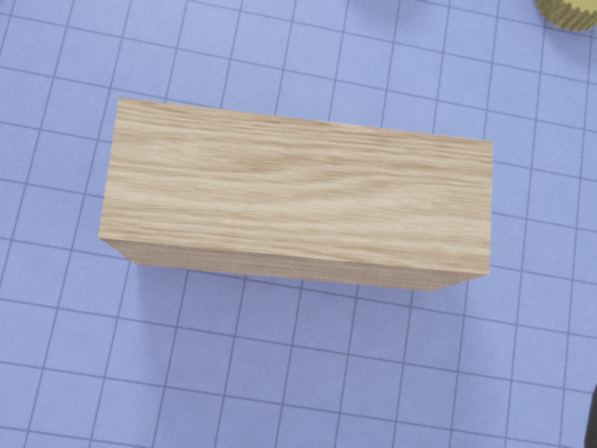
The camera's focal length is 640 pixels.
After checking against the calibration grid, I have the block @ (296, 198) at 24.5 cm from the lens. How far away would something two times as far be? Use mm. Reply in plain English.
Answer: That comes to 490 mm.
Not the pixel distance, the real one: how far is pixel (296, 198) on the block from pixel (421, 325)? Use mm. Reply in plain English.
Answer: 117 mm
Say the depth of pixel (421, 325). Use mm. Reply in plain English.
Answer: 323 mm from the camera.
